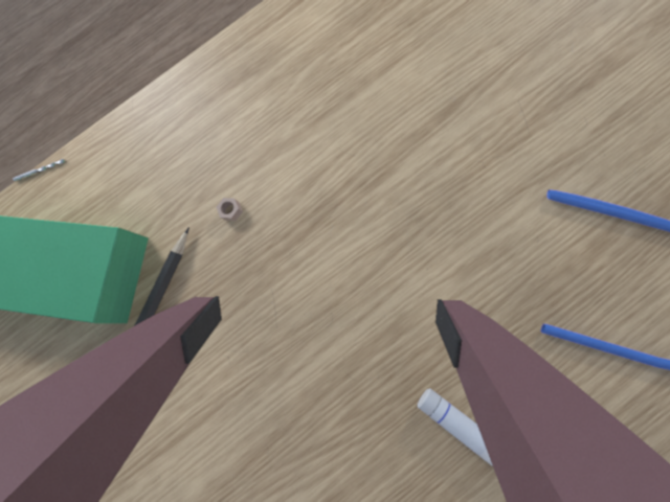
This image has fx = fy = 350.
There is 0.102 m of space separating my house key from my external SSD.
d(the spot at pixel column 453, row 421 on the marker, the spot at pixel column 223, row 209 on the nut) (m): 0.224
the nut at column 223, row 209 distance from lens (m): 0.28
